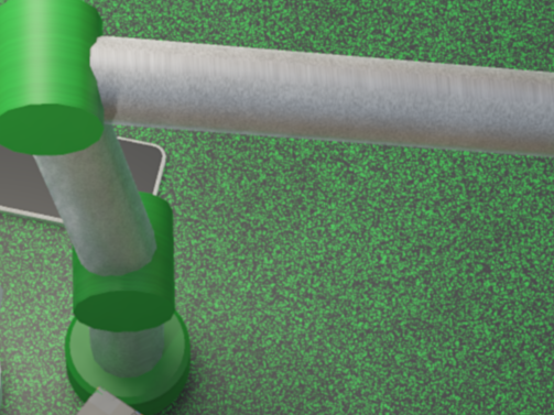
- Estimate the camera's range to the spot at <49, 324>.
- 232cm
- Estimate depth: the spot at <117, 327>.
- 217cm
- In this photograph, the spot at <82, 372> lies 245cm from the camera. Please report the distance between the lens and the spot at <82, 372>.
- 245cm
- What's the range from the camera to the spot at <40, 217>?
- 254cm
